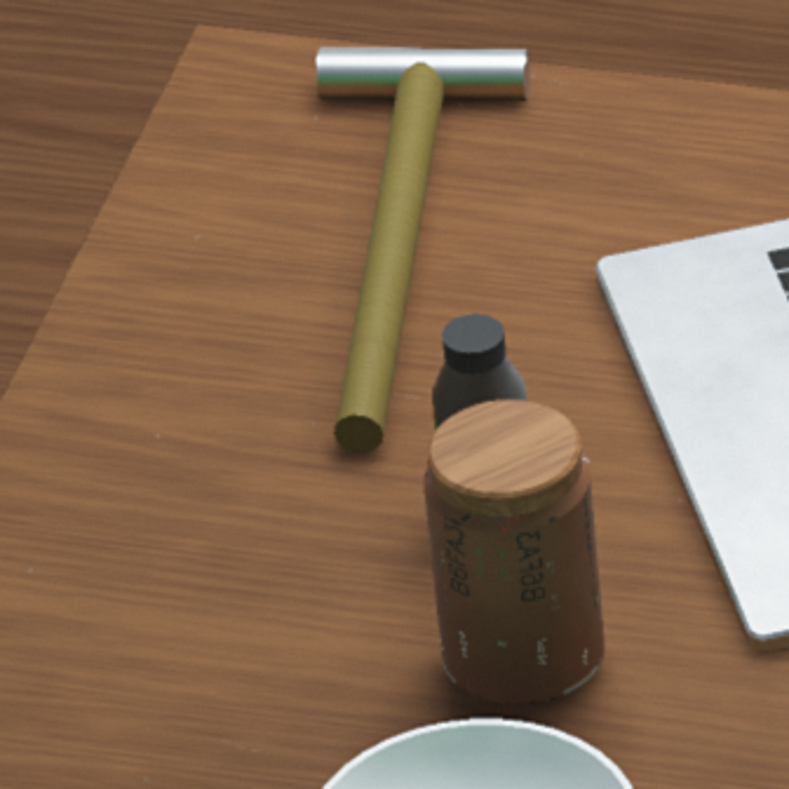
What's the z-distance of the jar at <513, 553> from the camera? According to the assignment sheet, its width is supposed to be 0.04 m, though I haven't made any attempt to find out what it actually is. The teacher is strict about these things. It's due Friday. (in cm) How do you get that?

True span ≈ 7.6 cm
Edge pixels: (433, 560), (594, 544)
Apparent span = √((594 - 433)² + (560 - 544)²) = 162 px
Focal length ≈ 6780 px
Depth = focal length · true span / apparent span = 6780 · 7.6 / 162 = 318.1 cm
